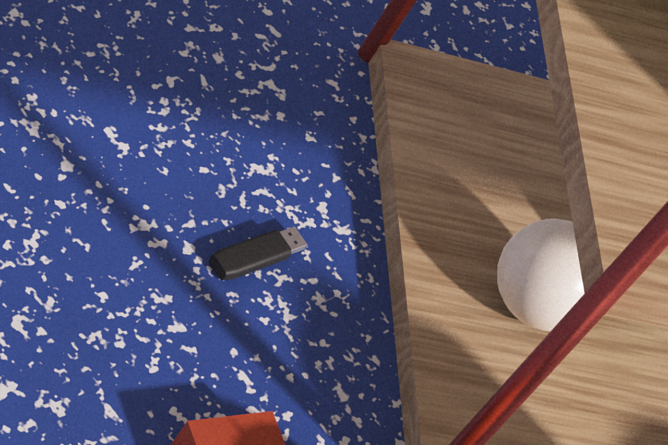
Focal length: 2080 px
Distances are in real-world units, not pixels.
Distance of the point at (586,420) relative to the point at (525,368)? 159 millimetres.
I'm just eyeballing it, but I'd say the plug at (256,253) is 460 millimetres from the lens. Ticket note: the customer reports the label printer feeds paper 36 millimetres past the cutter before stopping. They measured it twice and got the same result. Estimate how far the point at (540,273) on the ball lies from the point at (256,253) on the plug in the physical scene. 140 millimetres.
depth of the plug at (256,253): 1021 millimetres.
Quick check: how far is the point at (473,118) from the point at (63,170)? 242 millimetres.
